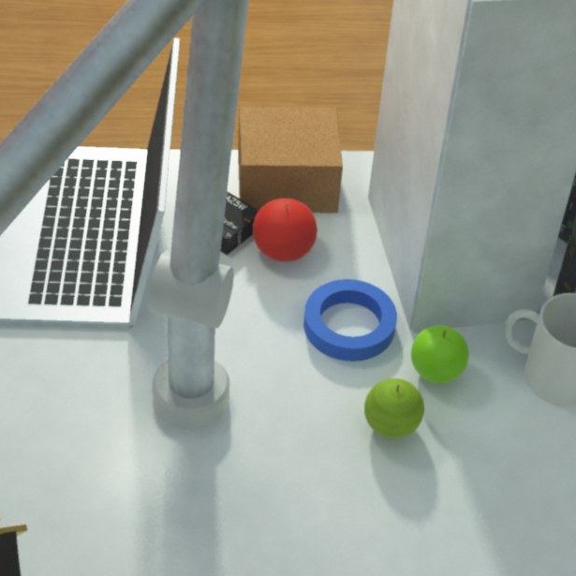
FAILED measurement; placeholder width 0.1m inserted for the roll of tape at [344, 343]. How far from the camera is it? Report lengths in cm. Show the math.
Physical size ~ 11.0 cm
Endpoints: (305, 312), (394, 327)
Size in pixels = sqrt((394 - 305)**2 + (327 - 312)**2) = 90 px
Focal length ~ 1350 px
Distance = focal length * physical size / size in pixels = 1350 * 11.0 / 90 = 165.0 cm
